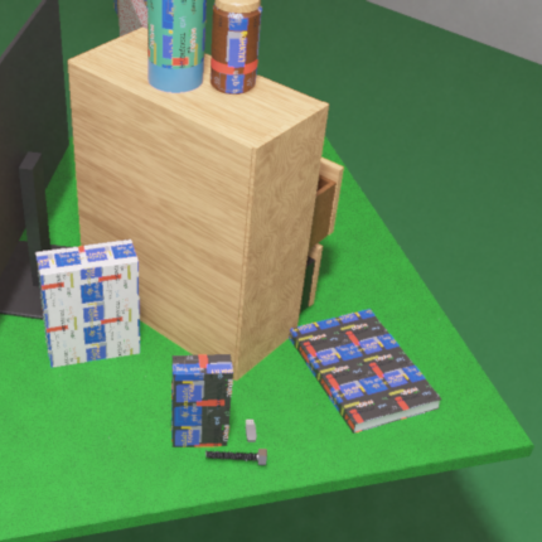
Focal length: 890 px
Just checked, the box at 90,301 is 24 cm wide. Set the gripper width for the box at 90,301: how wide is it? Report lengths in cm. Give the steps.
Real size = 24.0 cm (from the question)
Answer: 24.0 cm
